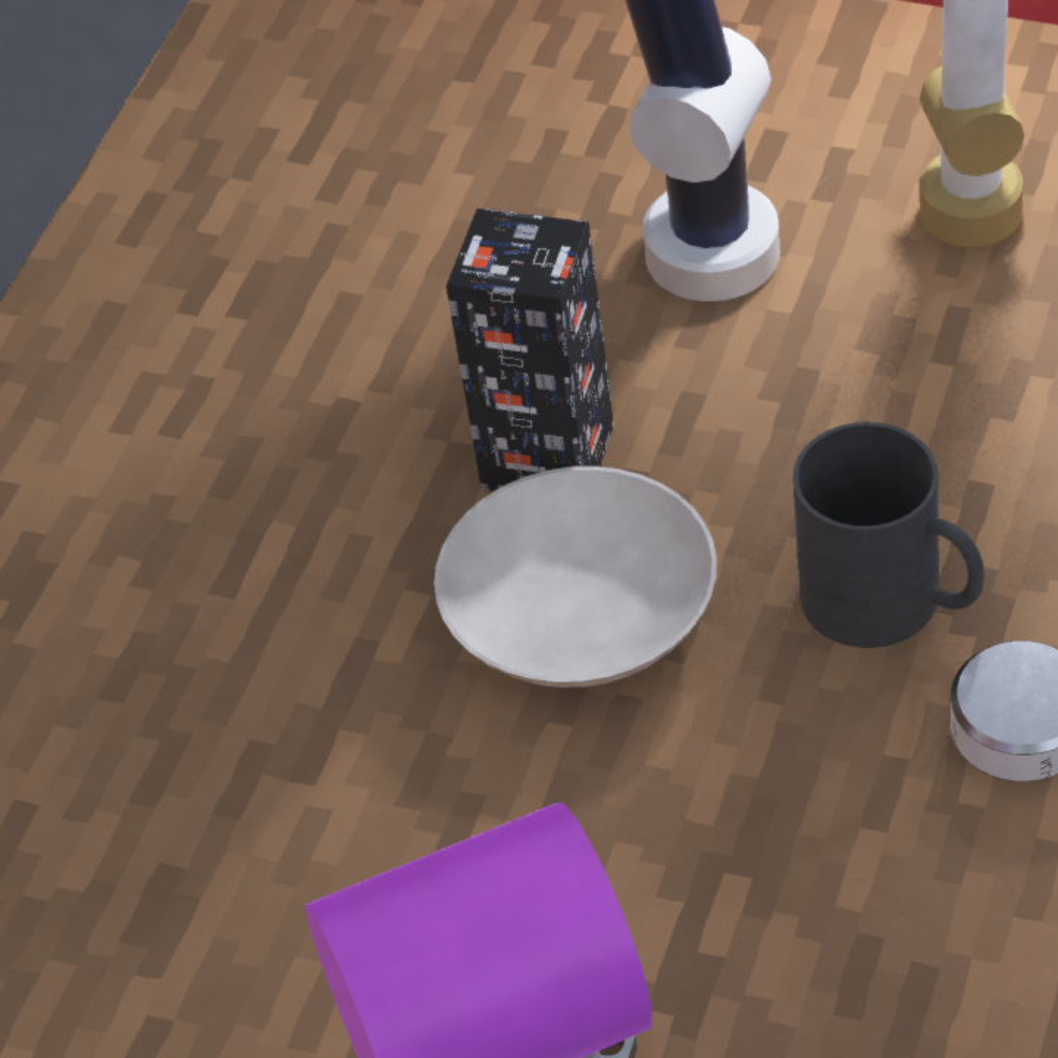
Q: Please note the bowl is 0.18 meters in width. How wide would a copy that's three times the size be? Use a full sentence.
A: That would be 0.54 meters.
